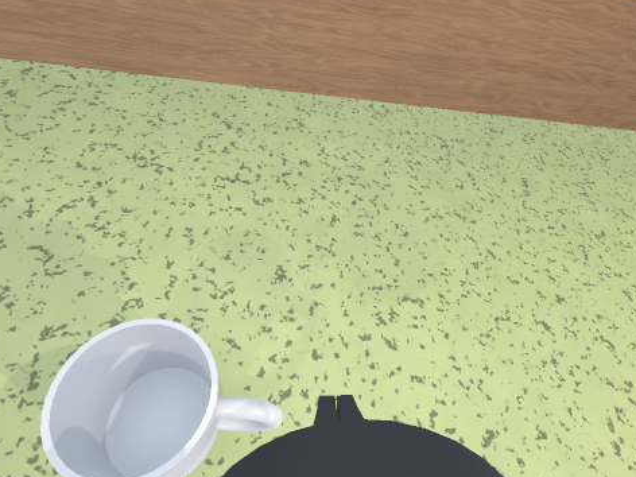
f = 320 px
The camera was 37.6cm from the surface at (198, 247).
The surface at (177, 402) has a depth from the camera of 27.2cm.
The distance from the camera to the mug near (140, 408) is 26.3cm.
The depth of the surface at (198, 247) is 37.6cm.
